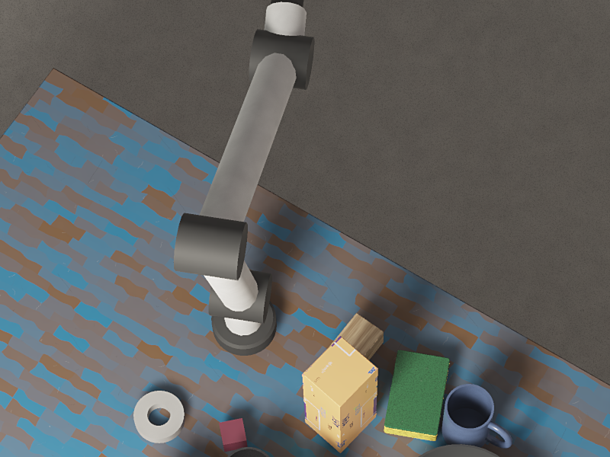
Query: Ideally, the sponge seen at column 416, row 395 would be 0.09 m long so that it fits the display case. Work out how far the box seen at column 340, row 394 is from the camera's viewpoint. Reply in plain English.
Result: I'd say 2.72 m.
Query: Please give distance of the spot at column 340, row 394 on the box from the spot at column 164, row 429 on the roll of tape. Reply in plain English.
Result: It's about 0.3 m.
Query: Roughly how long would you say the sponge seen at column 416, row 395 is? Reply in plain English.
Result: 0.12 m, roughly.
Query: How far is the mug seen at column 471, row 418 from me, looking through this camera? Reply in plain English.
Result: I'd say 2.91 m.
